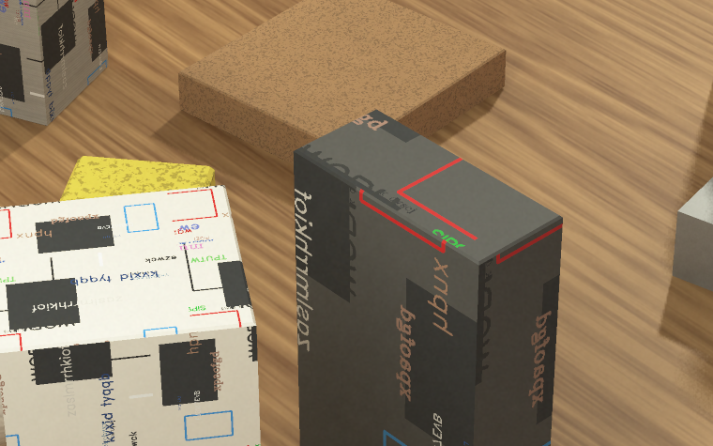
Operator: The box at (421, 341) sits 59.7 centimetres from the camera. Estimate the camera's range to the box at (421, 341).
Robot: 59.7 centimetres.
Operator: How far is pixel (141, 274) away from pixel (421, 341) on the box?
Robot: 10.8 centimetres.
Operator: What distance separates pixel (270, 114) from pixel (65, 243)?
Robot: 30.5 centimetres.
